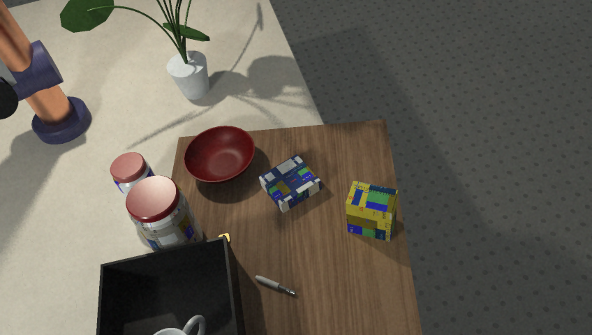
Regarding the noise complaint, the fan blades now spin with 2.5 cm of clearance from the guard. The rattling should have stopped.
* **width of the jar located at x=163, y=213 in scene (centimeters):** 8
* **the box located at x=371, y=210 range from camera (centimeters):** 76
